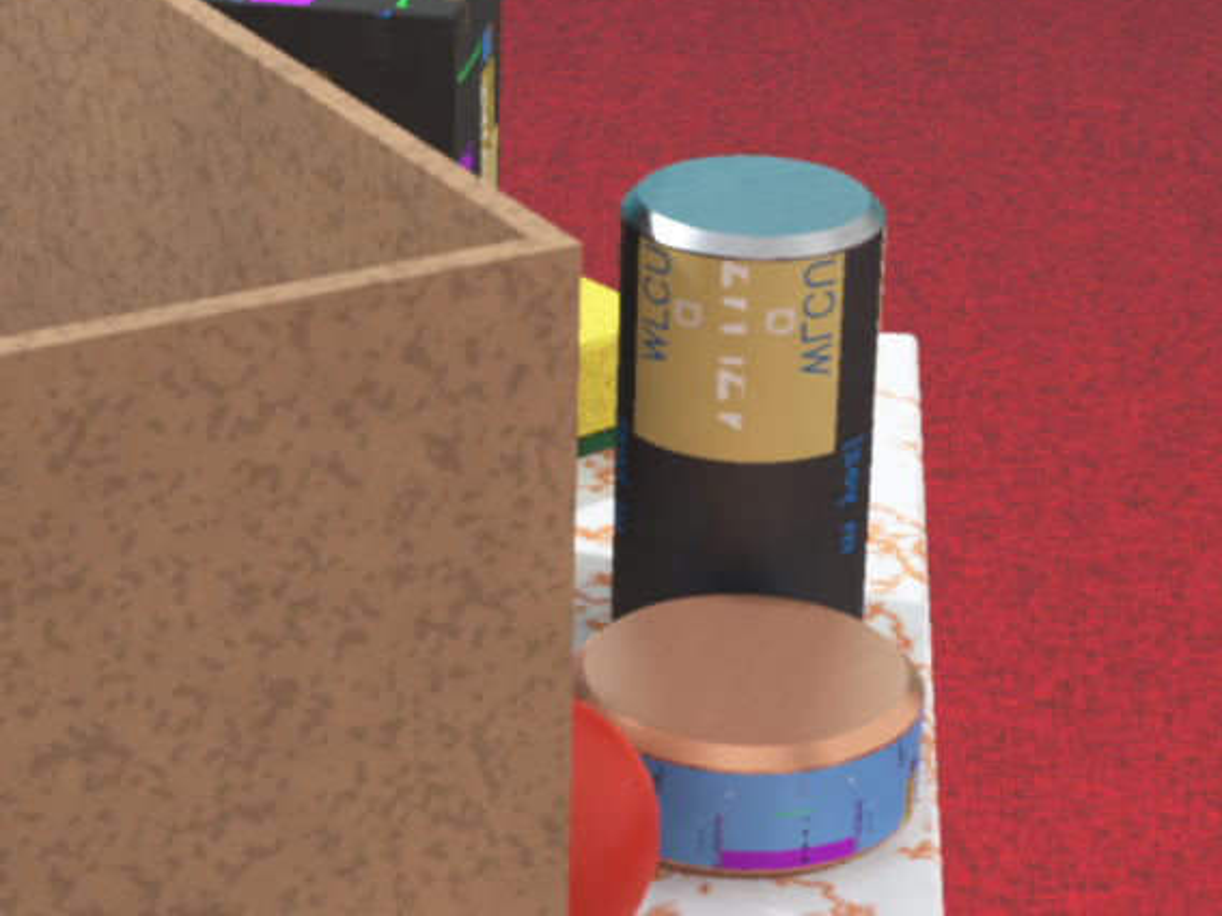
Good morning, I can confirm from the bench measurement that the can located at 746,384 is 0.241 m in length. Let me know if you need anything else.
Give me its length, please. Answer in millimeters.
241 millimeters.

